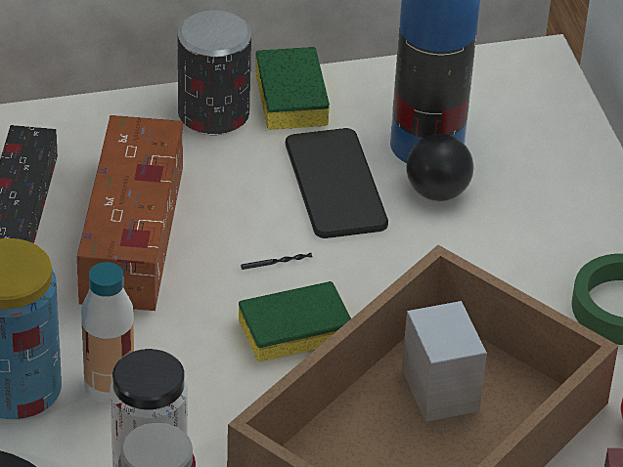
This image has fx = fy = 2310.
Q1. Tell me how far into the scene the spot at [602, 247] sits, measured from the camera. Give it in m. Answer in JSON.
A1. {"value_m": 2.26}

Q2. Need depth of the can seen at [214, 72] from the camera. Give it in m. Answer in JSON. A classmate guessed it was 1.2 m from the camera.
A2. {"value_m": 2.3}

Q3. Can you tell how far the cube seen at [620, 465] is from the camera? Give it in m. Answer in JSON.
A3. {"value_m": 2.02}

